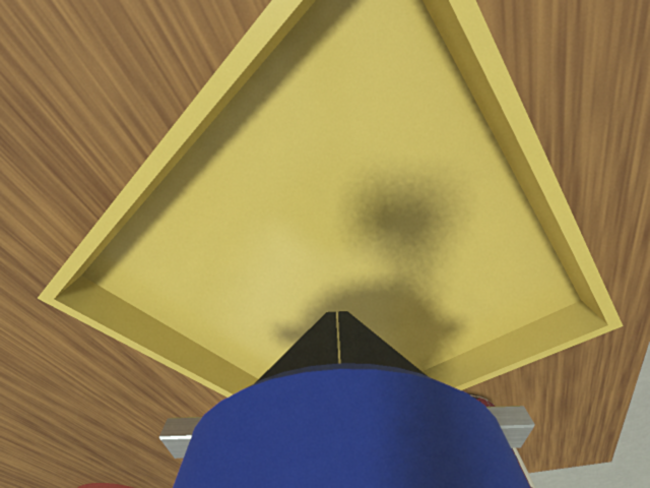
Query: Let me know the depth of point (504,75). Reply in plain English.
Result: Its depth is about 8.4 centimetres.
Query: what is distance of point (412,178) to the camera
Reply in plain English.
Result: Estimated at 12 centimetres.
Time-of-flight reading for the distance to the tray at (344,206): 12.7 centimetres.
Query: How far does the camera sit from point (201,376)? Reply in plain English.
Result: Depth: 16.8 centimetres.
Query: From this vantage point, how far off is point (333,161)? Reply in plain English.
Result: Depth: 11.6 centimetres.
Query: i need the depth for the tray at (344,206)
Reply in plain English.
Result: The depth is 12.7 centimetres.
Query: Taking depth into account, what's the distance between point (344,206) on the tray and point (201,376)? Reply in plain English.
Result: Straight line: 13.4 centimetres.
